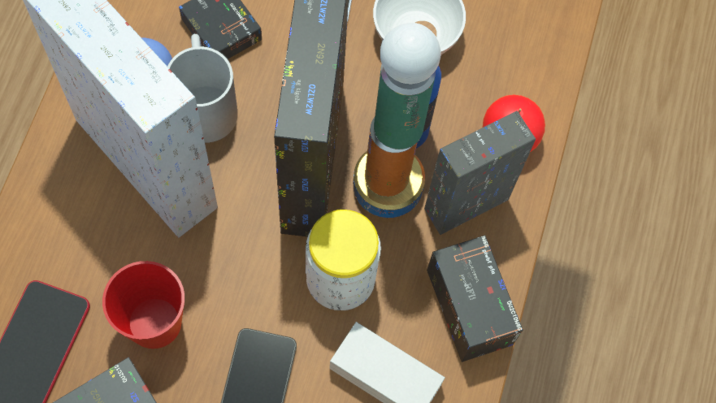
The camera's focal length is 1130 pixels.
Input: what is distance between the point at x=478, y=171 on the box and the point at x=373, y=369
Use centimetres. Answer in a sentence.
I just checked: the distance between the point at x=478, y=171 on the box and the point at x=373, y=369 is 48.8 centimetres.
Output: The answer is 48.8 centimetres.
